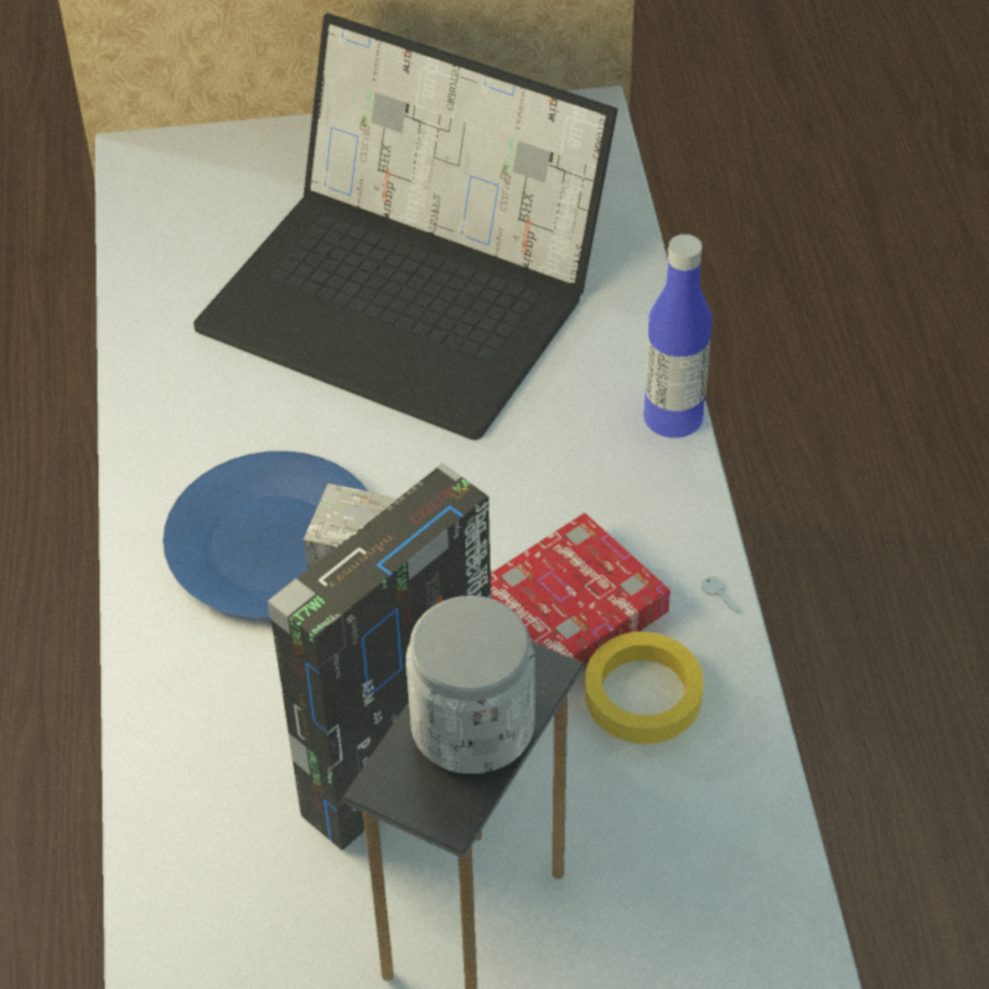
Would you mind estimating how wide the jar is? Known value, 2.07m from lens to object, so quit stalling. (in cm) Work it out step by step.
Distance from the camera ≈ 207.0 cm (given)
Edge pixels: (408, 684), (533, 684)
Span in pixels = 533 - 408 = 125 px
Focal length ≈ 2160 px
Actual span = distance from the camera · span in pixels / focal length = 207.0 · 125 / 2160 = 12.0 cm
